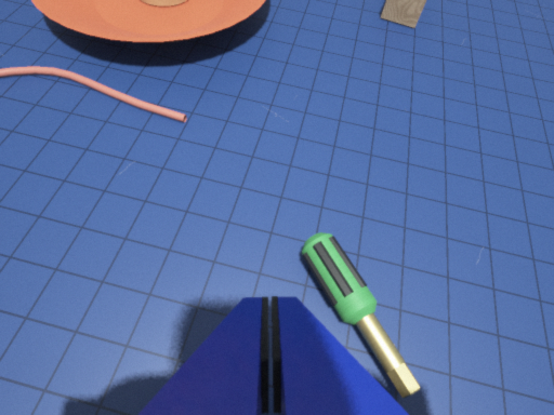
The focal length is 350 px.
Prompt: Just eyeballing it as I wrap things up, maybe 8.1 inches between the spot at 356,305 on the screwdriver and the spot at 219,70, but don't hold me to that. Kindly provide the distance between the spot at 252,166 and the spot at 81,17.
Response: 6.2 inches

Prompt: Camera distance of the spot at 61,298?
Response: 5.8 inches

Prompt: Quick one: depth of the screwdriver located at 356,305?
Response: 5.5 inches

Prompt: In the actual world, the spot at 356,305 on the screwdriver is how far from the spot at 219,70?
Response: 6.8 inches

